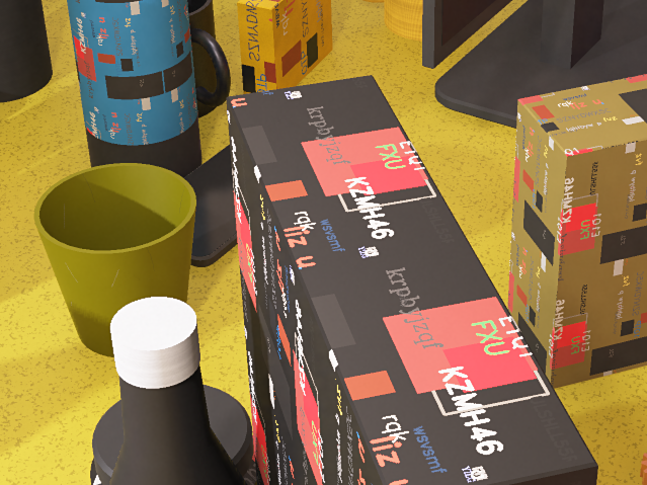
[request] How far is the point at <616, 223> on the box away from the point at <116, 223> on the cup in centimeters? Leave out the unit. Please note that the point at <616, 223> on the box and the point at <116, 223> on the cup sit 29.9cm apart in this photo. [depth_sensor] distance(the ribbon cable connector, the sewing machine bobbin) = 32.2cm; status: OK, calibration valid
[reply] 29.9
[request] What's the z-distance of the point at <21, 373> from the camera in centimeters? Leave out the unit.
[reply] 86.6
